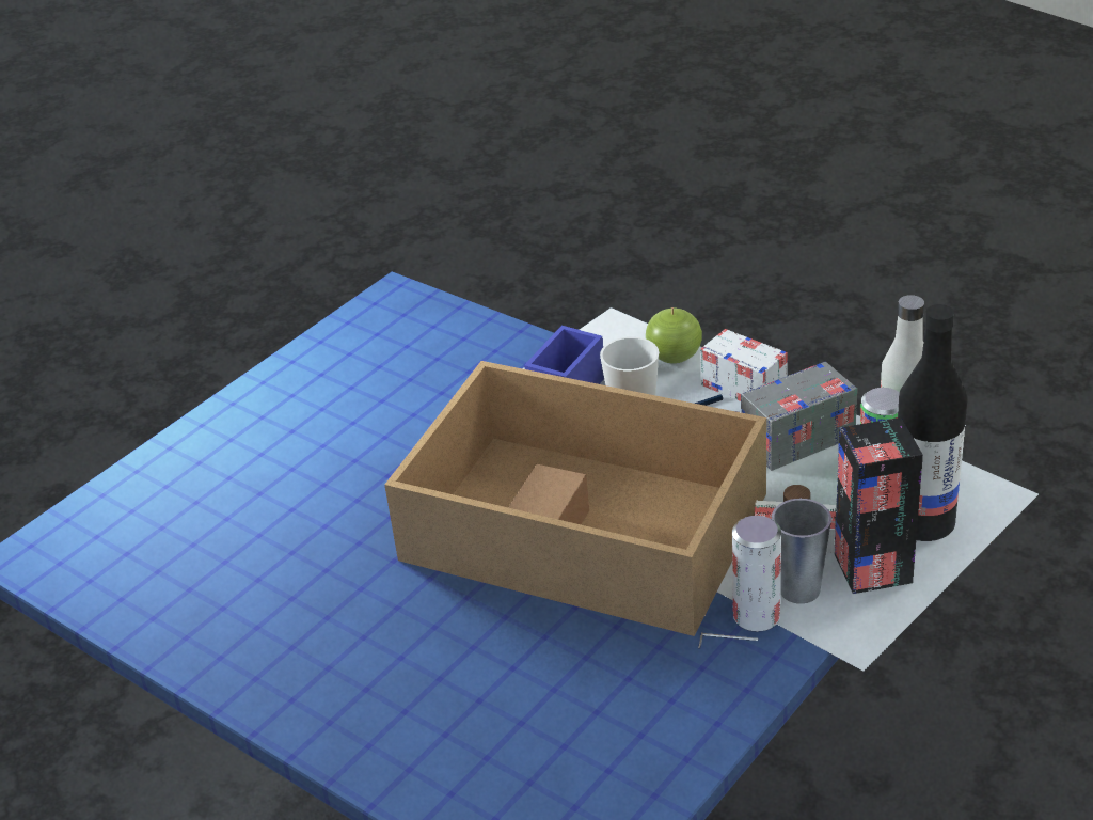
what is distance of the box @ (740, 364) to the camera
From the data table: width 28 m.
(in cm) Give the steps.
28 m can't be right, so I'll go by the picture.
True span ≈ 10.7 cm
Endpoints: (700, 352), (774, 381)
Span in pixels = √((774 − 700)² + (381 − 352)²) = 79 px
Focal length ≈ 1640 px
Distance = focal length × true span / span in pixels = 1640 × 10.7 / 79 = 222.1 cm
